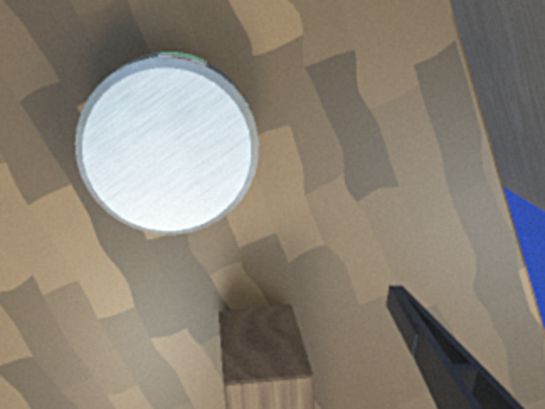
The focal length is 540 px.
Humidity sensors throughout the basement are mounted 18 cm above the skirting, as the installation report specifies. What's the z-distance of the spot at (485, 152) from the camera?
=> 30.1 cm
